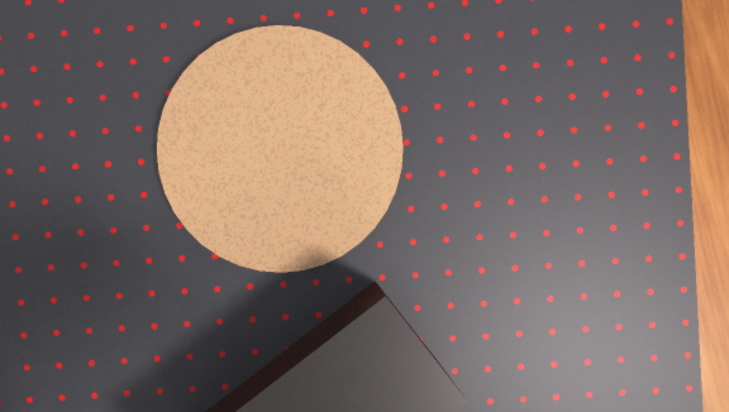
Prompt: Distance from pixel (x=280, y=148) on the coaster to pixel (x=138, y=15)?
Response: About 75 mm.

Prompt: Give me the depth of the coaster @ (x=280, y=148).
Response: About 290 mm.

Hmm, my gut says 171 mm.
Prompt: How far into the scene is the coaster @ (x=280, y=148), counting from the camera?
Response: About 290 mm.

